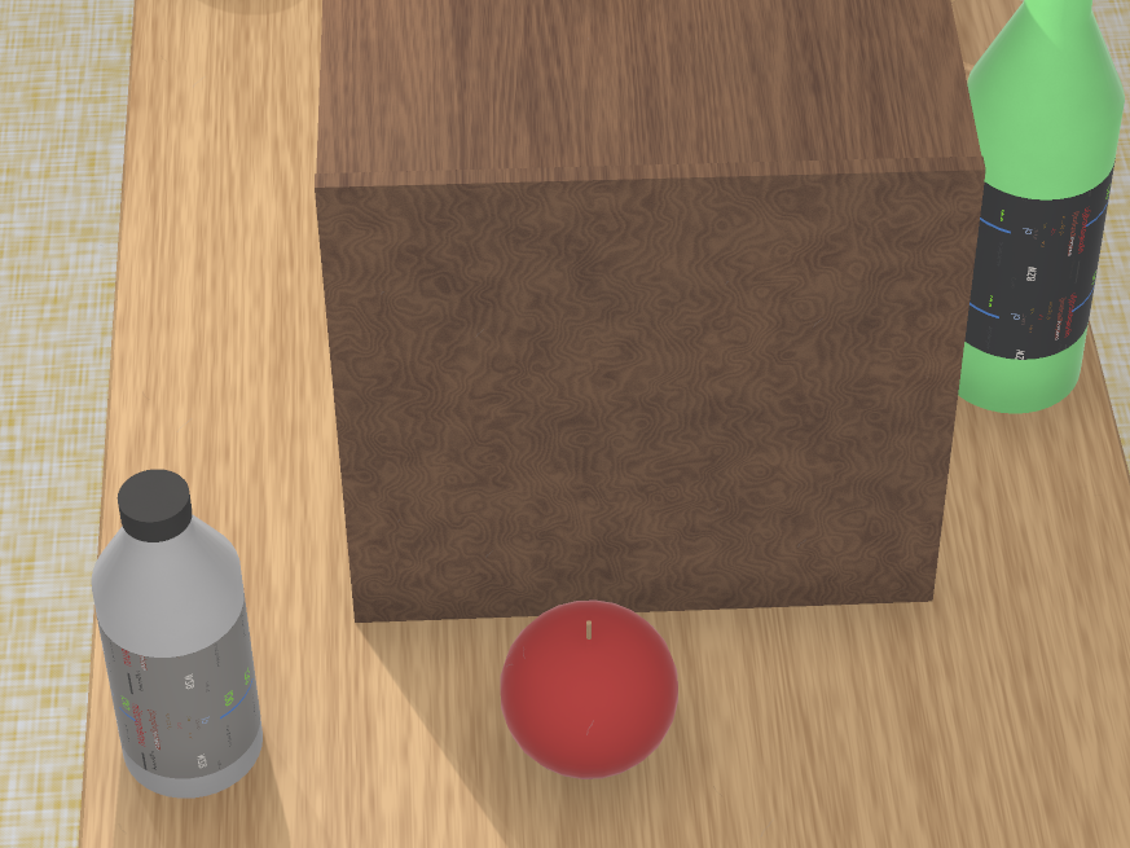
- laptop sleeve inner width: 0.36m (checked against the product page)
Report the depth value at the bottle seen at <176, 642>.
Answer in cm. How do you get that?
True span: about 6.2 cm
Edges: (102, 643), (247, 623)
Apparent span = sqrt((247 - 102)^2 + (643 - 623)^2) = 146 px
Focal length: about 2970 px
Depth = focal length * true span / apparent span = 2970 * 6.2 / 146 = 126.1 cm
